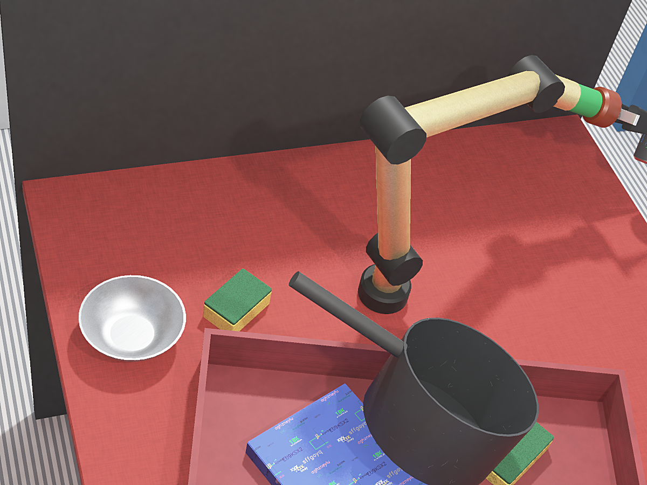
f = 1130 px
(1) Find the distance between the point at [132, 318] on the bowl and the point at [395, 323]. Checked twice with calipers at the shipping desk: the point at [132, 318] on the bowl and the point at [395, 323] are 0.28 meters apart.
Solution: 0.28 meters
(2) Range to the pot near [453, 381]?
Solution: 1.13 meters
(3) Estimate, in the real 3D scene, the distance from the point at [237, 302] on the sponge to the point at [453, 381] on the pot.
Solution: 0.24 meters
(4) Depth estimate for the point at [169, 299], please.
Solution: 1.17 meters
